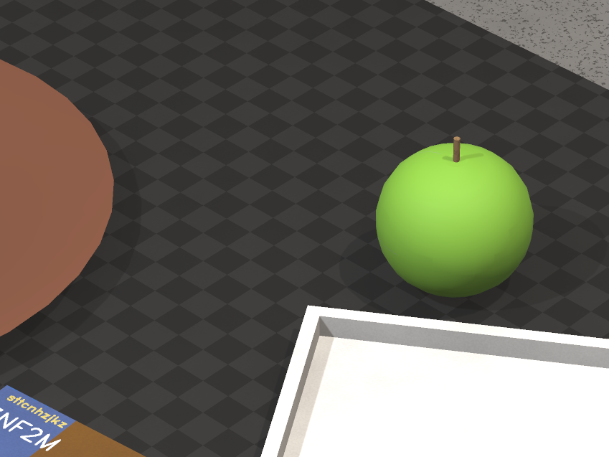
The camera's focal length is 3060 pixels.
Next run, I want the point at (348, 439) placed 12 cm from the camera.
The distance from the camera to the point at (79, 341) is 116.1 cm.
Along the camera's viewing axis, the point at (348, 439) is 110.9 cm out.
